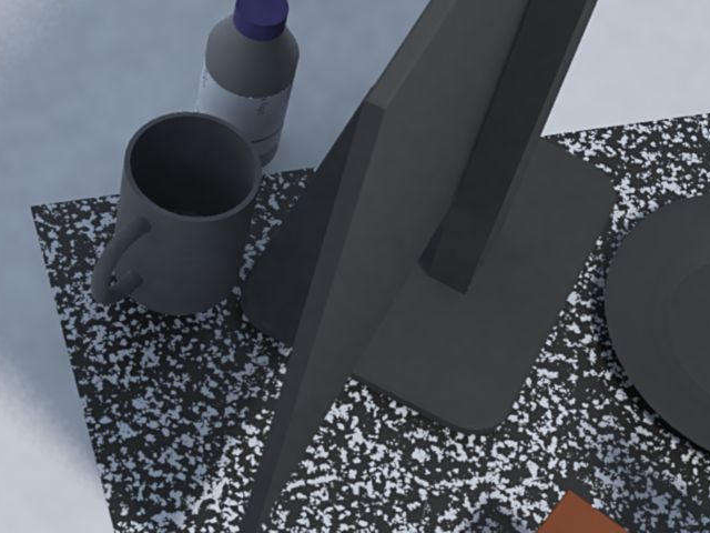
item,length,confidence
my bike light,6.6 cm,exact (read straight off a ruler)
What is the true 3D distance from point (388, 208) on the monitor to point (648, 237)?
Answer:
I get 40 cm.
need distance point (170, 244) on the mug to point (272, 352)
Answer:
Just about 9.6 cm.
